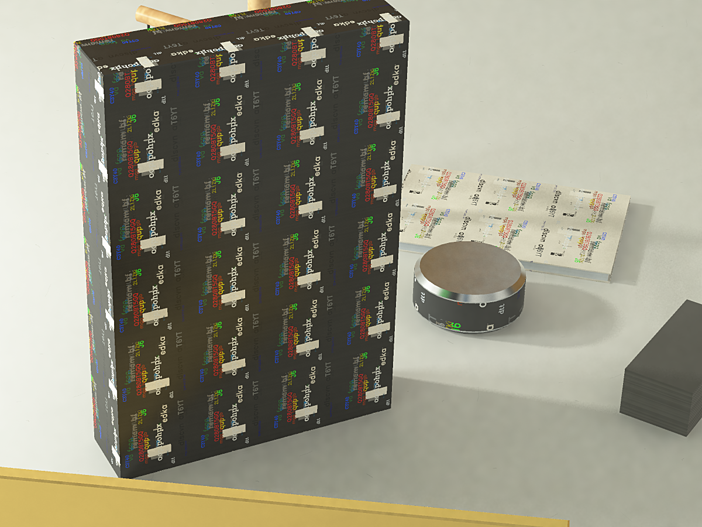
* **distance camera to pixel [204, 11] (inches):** 75
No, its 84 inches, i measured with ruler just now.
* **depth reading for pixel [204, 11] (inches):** 84
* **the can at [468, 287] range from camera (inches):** 62
